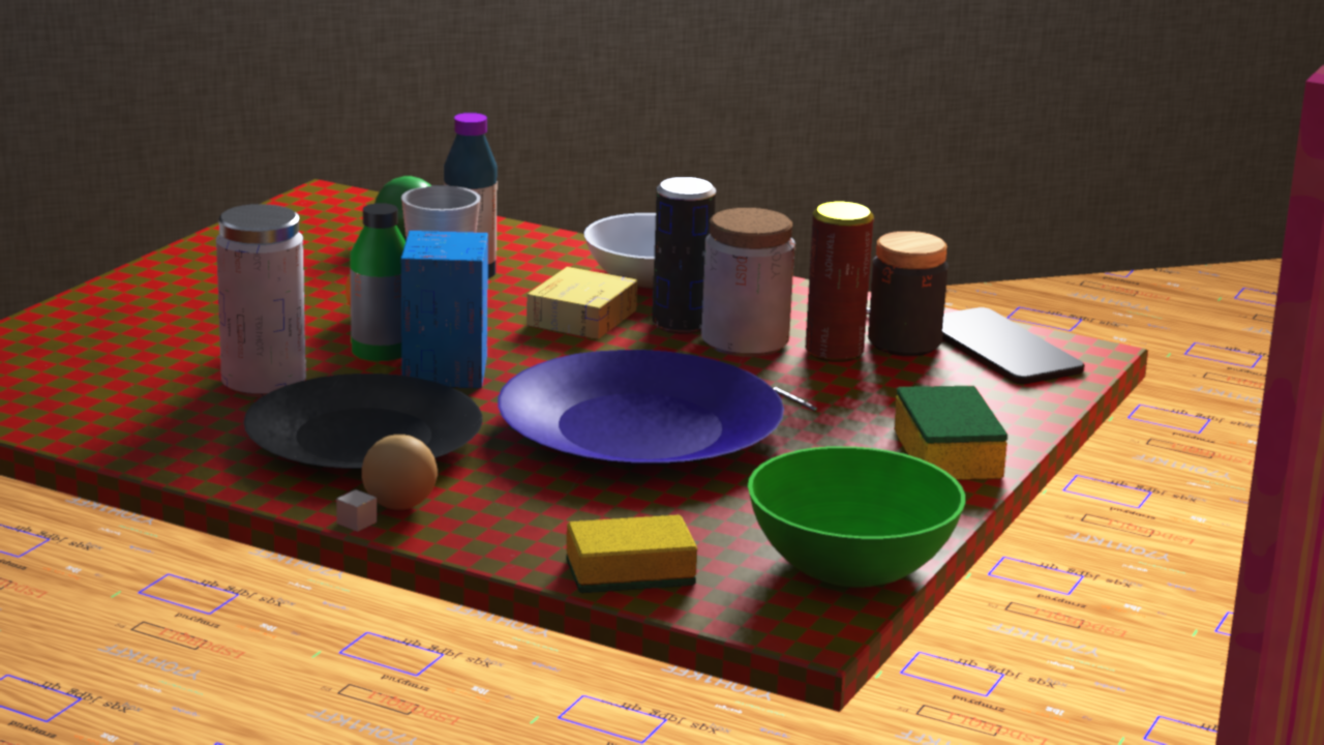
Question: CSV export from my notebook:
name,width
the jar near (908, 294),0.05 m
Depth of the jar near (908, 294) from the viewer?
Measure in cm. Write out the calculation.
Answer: Actual size = 5.0 cm (given)
Endpoints: (871, 291), (944, 297)
Apparent size = sqrt((944 - 871)^2 + (297 - 291)^2) = 73 px
Focal length ≈ 2460 px
Depth = focal length * actual size / apparent size = 2460 * 5.0 / 73 = 168.5 cm
